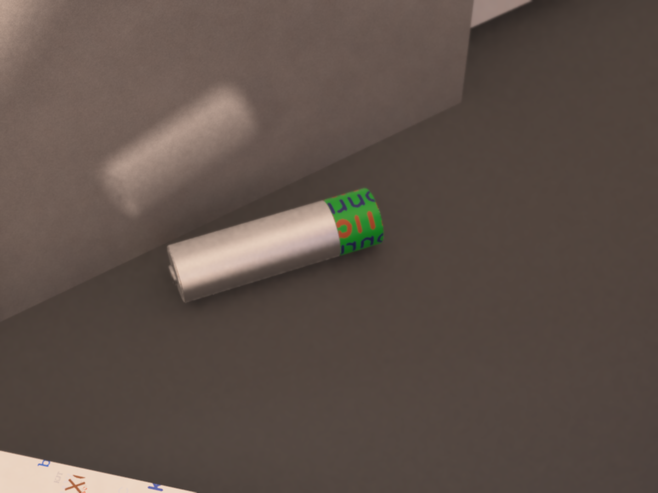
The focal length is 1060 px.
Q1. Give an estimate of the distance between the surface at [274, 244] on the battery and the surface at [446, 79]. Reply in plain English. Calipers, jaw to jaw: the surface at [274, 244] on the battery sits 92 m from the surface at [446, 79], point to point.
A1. 92 m can't be right. It looks like about 92mm.

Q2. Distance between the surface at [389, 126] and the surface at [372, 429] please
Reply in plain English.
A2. I get 114mm.

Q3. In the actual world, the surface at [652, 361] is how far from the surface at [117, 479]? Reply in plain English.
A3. It comes to 157mm.

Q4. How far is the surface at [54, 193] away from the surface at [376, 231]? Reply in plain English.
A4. The distance is about 97mm.

